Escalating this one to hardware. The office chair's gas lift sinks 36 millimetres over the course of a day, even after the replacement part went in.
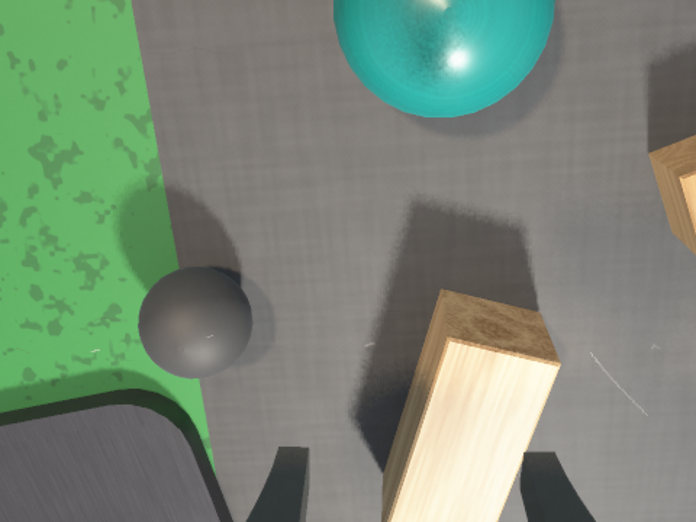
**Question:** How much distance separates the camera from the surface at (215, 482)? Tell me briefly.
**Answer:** Roughly 284 millimetres from the viewpoint.

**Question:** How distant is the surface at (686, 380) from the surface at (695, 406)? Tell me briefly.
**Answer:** About 12 millimetres apart.

